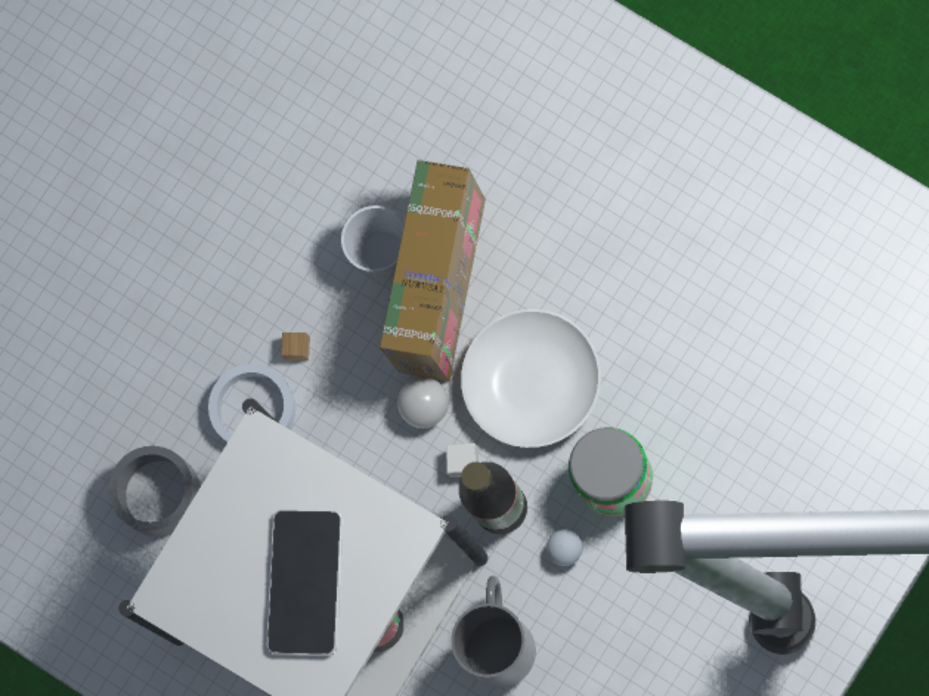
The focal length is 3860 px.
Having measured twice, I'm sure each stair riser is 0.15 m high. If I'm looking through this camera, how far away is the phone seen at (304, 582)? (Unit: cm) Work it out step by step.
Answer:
Real span ≈ 15.1 cm
Edges: (301, 654), (308, 510)
Span in the image = sqrt((308 - 301)^2 + (654 - 510)^2) = 144 px
Distance = focal length * real span / span in the image = 3860 * 15.1 / 144 = 404.8 cm
